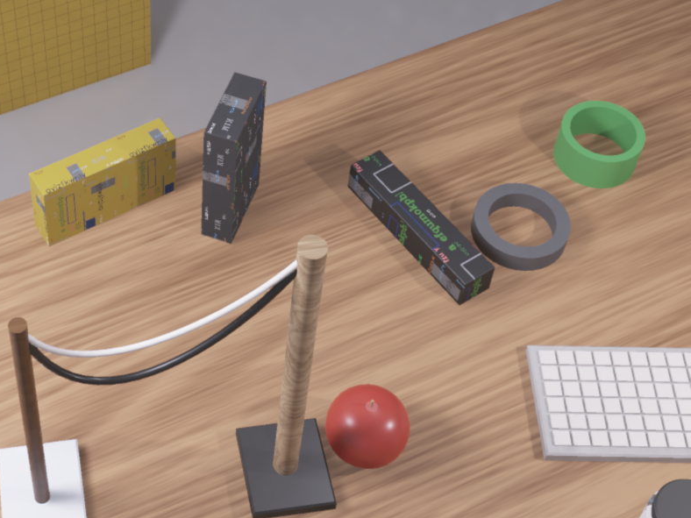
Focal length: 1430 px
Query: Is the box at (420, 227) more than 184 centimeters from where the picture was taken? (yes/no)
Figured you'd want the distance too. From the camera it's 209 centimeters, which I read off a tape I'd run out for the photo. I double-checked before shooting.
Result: yes
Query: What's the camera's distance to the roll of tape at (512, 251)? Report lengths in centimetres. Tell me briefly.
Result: The roll of tape at (512, 251) is at a depth of 209 centimeters.
